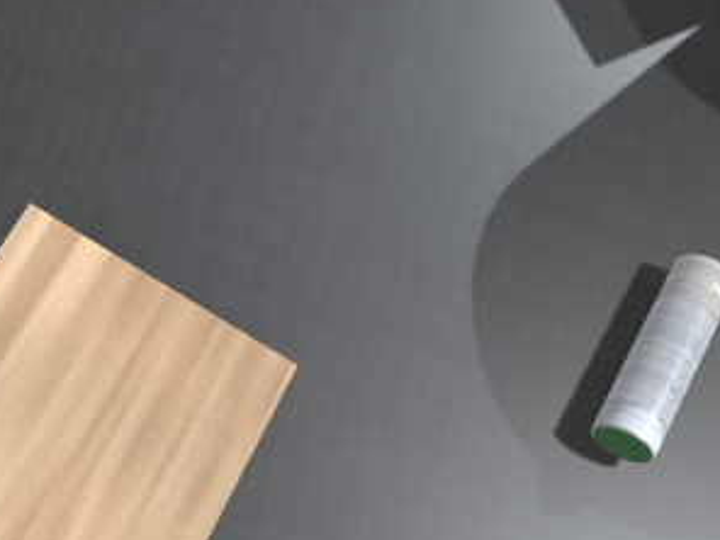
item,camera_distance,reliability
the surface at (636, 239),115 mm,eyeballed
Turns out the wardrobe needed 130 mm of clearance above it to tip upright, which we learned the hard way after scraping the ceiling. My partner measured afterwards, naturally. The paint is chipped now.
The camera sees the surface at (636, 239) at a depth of 301 mm.
